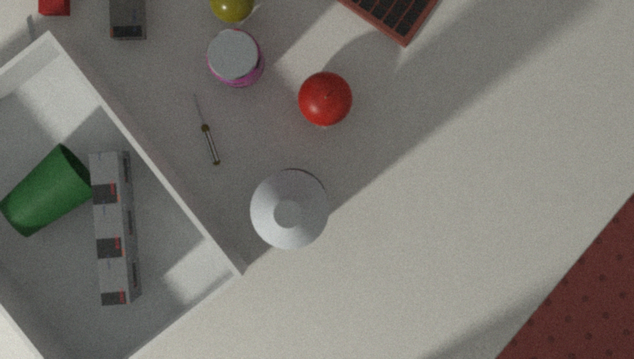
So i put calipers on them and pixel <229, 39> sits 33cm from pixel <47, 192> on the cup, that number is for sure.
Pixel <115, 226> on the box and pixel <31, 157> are 19cm apart.
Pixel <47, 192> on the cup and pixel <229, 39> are 33cm apart.
